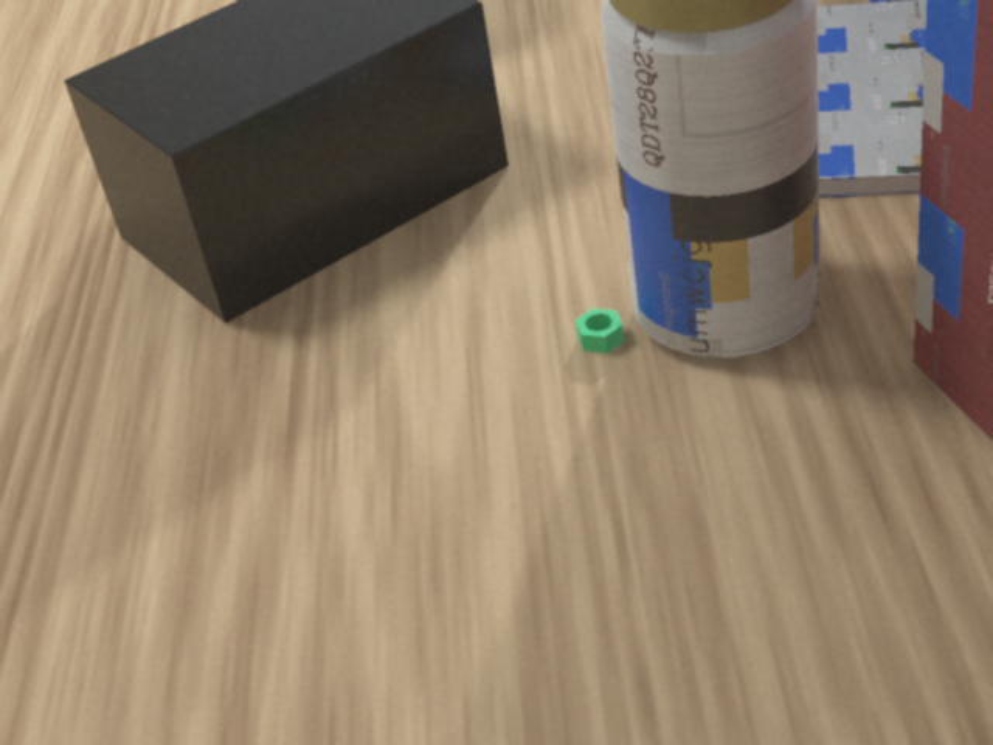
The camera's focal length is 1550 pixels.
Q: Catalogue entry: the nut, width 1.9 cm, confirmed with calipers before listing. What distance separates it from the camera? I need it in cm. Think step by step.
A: Physical span ~ 1.9 cm (given)
Edge pixels: (577, 331), (622, 331)
Apparent span = 622 - 577 = 45 px
Depth = focal length * physical span / apparent span = 1550 * 1.9 / 45 = 65.4 cm
